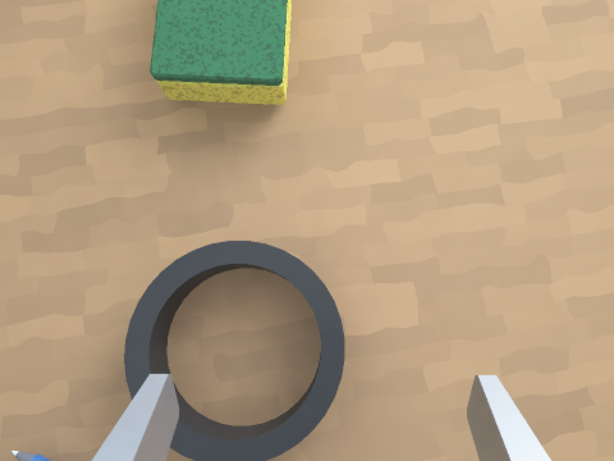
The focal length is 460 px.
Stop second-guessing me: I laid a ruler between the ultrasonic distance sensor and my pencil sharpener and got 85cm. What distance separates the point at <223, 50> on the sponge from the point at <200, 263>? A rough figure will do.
10cm
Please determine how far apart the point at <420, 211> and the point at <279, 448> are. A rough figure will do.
13cm
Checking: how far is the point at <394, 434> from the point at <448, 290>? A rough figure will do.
8cm
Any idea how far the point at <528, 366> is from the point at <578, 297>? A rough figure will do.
4cm
